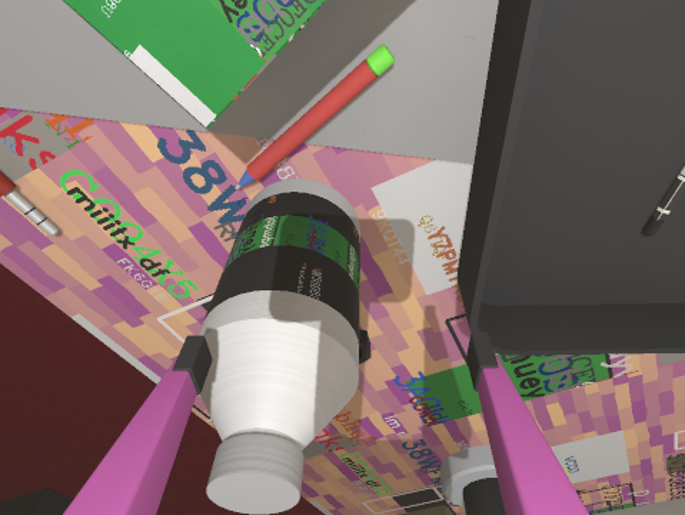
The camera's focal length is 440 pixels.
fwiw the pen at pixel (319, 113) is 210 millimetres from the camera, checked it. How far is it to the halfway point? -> 105 millimetres.
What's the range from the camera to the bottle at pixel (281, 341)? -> 155 millimetres.
